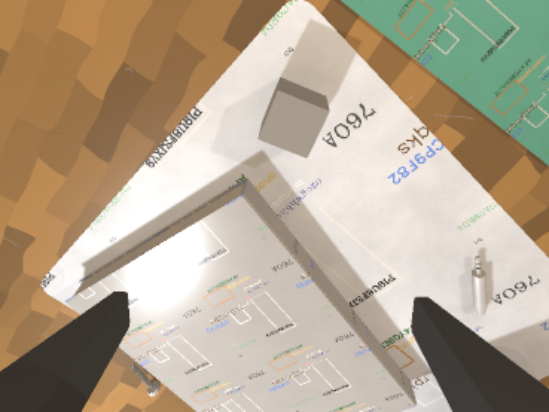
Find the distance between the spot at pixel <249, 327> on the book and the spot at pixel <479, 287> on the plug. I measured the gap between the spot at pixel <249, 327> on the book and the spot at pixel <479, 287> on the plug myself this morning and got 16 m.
Roughly 15.9 cm. The 16 m figure must have the wrong number or unit.
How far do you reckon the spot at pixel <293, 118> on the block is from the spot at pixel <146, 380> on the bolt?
roughly 26.4 cm
